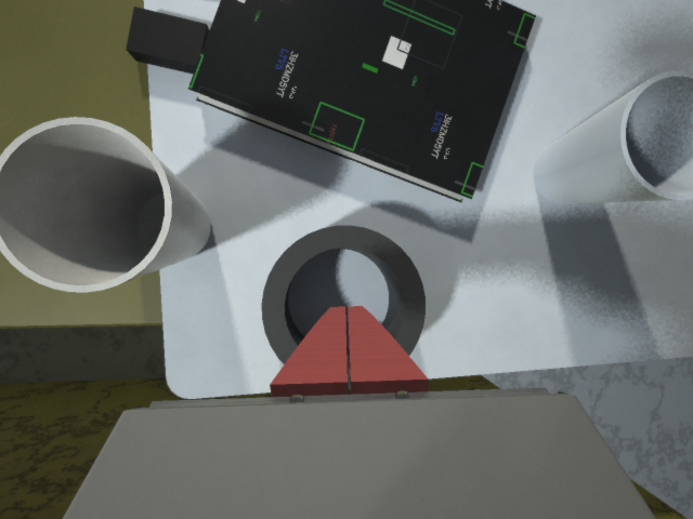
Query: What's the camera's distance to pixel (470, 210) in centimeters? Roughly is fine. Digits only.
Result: 30
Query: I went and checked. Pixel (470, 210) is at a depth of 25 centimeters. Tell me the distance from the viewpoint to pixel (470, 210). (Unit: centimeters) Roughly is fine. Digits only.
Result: 25
